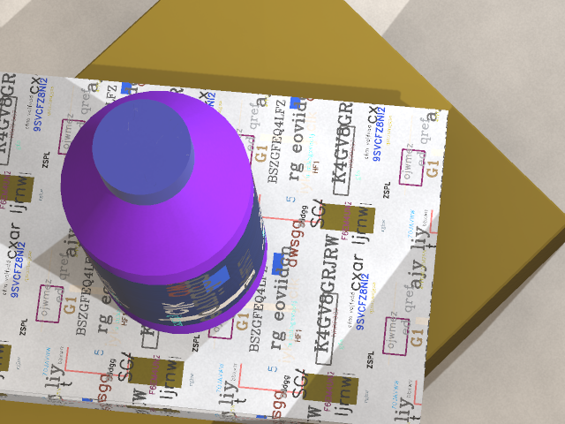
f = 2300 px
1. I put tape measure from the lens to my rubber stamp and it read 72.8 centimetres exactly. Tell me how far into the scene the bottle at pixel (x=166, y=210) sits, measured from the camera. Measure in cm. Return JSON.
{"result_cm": 70.8}
